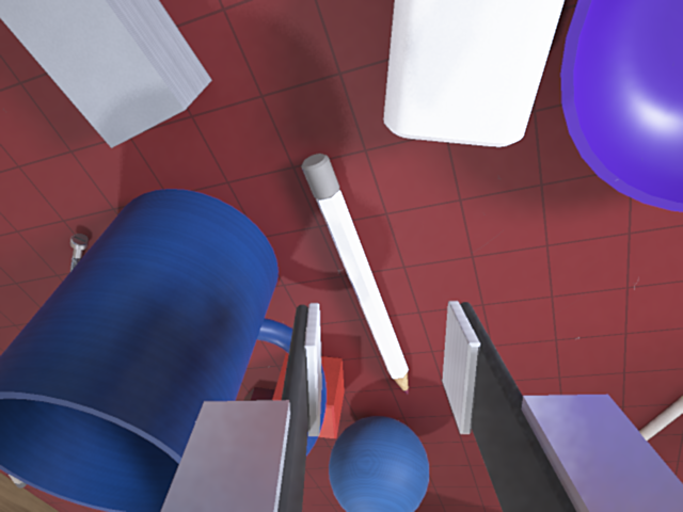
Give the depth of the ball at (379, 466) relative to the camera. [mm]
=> 251
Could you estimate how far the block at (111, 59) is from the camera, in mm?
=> 144
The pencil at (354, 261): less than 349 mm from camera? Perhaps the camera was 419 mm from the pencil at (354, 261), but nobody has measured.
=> yes
